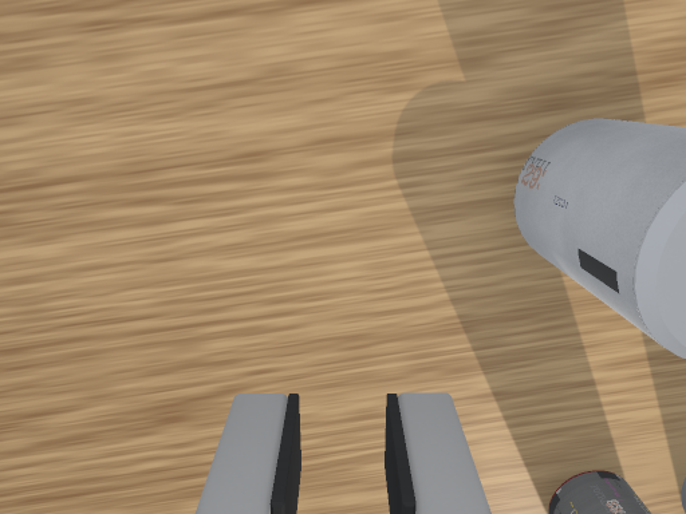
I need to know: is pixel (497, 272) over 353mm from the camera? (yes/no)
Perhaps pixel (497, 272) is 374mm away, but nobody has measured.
no
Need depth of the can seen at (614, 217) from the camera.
The can seen at (614, 217) sits about 171mm away.
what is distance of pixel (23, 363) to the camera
Roughly 273mm.
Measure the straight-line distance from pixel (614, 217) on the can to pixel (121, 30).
Estimated: 214mm.
